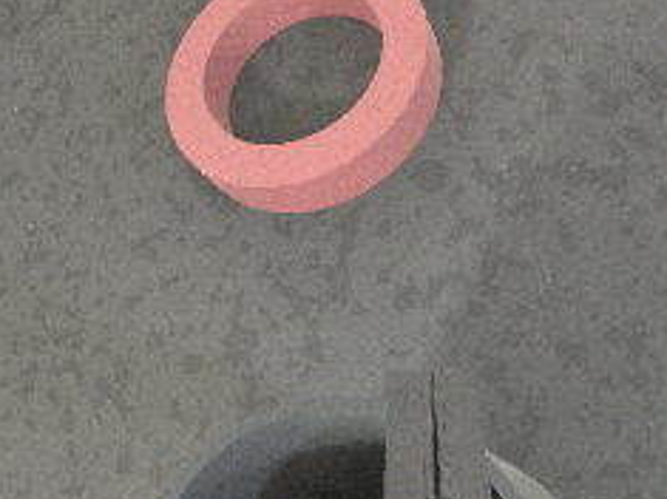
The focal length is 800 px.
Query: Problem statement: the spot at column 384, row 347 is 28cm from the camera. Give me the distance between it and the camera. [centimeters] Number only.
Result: 28
